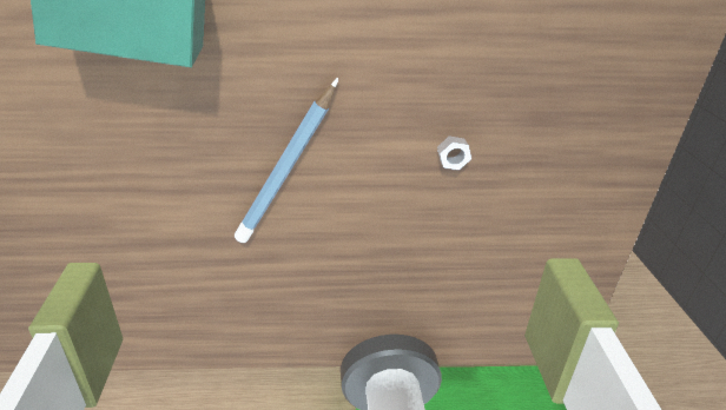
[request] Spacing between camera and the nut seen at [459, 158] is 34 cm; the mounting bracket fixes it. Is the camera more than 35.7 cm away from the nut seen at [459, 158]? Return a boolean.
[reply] false
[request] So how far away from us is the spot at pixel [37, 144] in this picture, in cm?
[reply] 30.7 cm
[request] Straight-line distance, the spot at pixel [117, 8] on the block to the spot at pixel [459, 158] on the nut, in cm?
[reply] 21.5 cm
